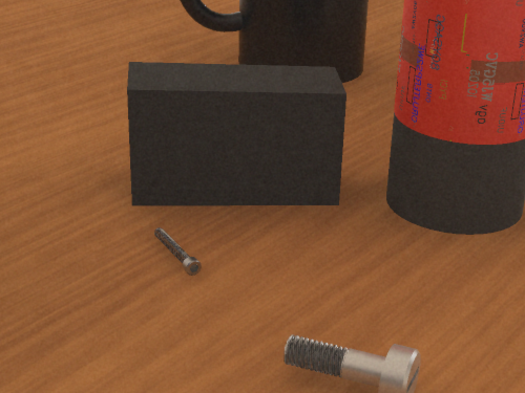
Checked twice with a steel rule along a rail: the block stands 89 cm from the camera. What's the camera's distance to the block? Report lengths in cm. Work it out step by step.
Distance from the camera ~ 89.0 cm (given)
No estimate is needed, so the answer is 89.0 cm.
